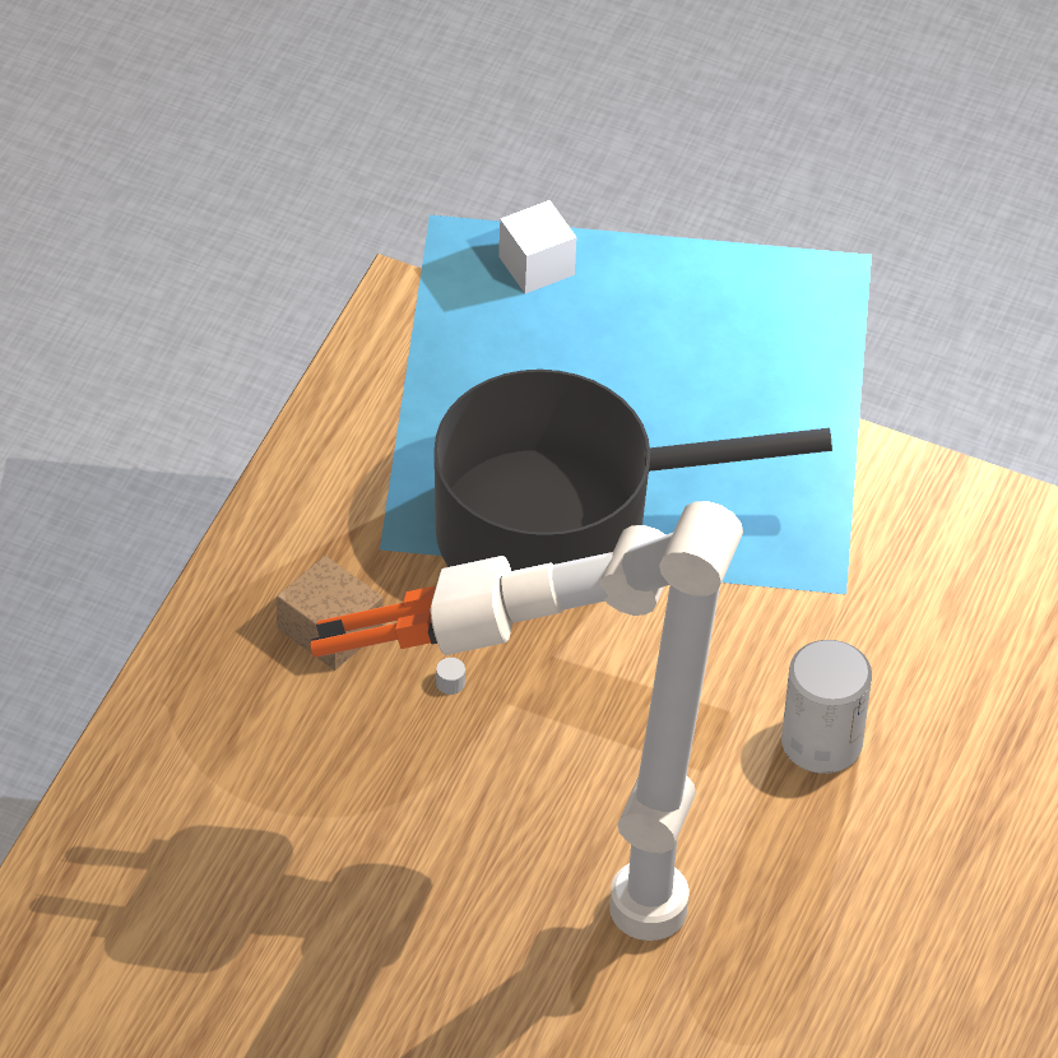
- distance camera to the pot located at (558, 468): 4.84m
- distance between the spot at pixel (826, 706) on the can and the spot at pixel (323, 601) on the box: 0.48m
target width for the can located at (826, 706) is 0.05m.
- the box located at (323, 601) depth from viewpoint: 4.68m
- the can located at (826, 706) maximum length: 0.12m
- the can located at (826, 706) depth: 4.54m
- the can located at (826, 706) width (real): 0.07m
